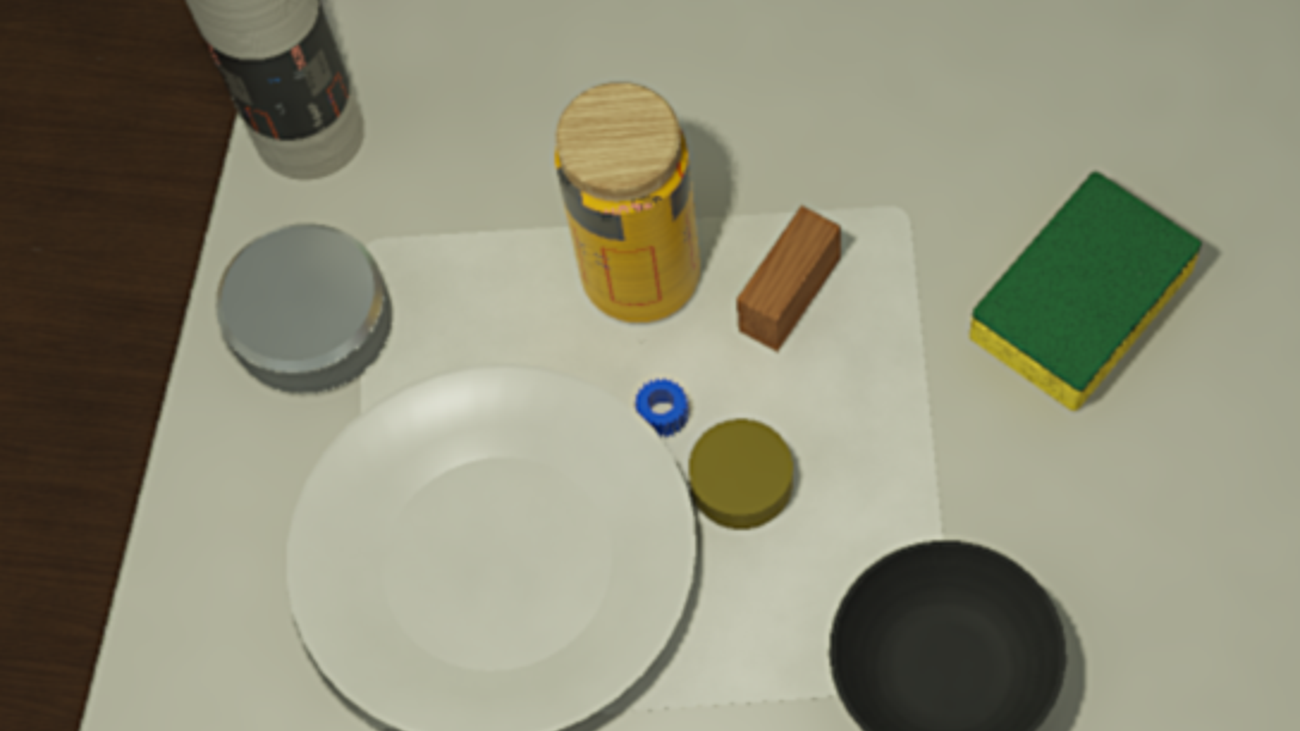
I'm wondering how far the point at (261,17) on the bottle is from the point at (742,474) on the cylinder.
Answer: 31.7 cm
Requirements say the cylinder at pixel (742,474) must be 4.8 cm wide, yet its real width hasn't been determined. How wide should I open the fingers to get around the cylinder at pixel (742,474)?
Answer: 5.1 cm
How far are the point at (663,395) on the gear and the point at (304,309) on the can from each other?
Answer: 18.6 cm
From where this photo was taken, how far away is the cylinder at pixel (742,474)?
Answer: 106.3 cm
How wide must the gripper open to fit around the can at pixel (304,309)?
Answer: 8.2 cm
